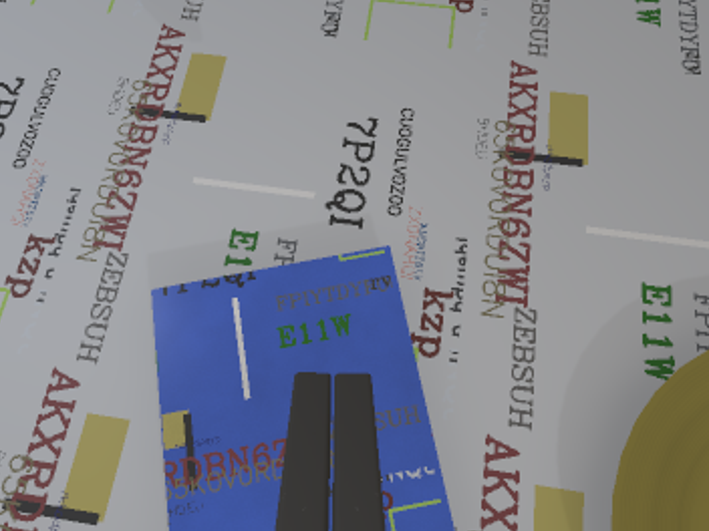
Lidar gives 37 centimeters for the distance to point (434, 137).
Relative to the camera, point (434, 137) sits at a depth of 37 centimeters.
